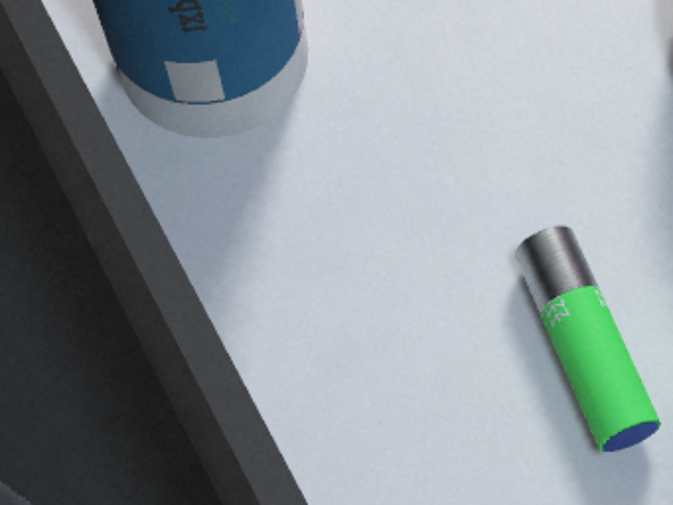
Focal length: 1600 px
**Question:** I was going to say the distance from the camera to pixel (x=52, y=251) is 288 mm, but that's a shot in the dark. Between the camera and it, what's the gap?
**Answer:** About 371 mm

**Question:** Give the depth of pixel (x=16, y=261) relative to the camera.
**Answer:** About 370 mm

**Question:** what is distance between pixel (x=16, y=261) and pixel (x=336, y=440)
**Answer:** About 85 mm

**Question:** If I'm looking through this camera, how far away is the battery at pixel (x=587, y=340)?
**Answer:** About 340 mm

